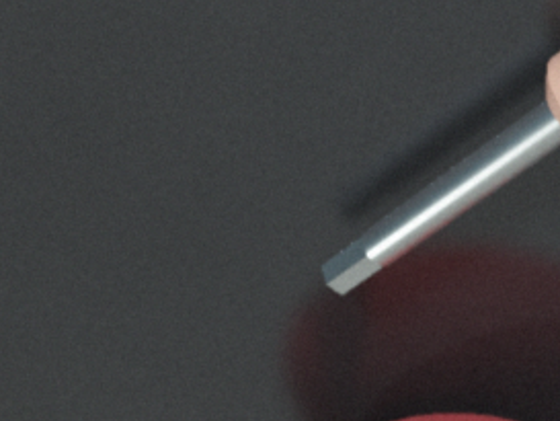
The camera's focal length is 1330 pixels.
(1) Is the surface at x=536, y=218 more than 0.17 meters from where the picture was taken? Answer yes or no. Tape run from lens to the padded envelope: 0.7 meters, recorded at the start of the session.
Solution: Yes.
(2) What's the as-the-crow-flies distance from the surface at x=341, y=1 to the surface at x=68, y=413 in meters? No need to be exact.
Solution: 0.11 meters.
